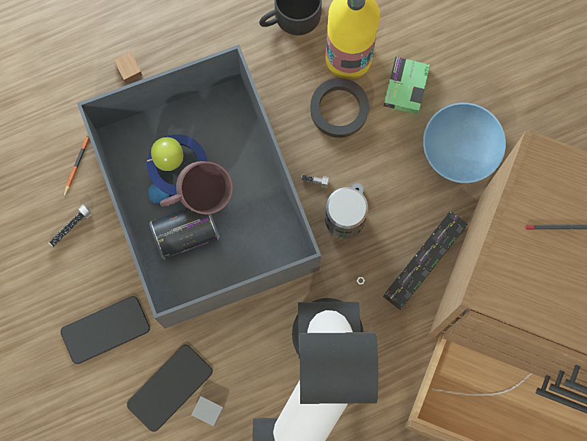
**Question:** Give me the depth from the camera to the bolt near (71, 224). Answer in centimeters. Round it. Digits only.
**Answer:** 235

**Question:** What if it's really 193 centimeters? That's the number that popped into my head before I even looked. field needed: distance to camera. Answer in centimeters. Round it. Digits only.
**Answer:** 235

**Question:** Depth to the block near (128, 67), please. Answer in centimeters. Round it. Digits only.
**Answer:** 240

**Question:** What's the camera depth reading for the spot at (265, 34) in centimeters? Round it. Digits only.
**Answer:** 243

